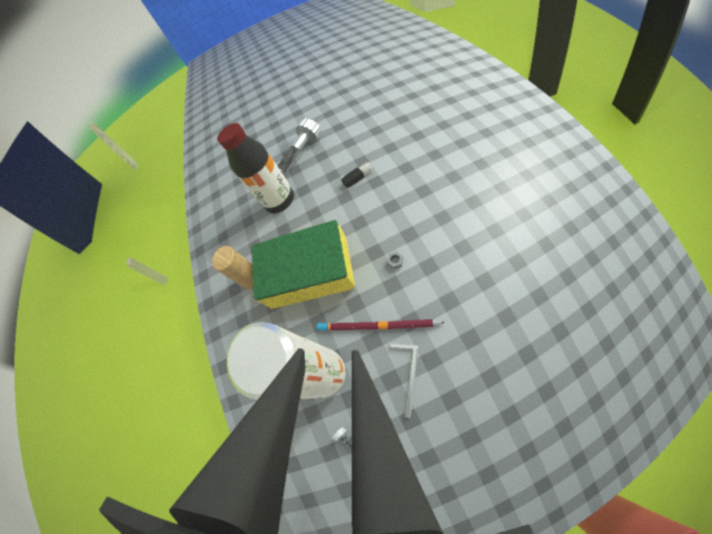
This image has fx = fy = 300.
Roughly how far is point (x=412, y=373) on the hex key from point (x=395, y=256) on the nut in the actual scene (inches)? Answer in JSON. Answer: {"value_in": 5}
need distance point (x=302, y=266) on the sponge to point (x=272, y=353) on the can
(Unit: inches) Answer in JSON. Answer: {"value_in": 5.5}
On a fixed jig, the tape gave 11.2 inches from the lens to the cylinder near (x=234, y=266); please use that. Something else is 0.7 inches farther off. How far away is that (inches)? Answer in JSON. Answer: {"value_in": 11.9}
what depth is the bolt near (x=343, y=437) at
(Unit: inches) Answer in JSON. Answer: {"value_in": 9.5}
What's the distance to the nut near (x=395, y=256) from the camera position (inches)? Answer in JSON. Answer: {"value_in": 11.9}
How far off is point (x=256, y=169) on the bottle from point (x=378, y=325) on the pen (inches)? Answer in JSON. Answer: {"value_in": 7.8}
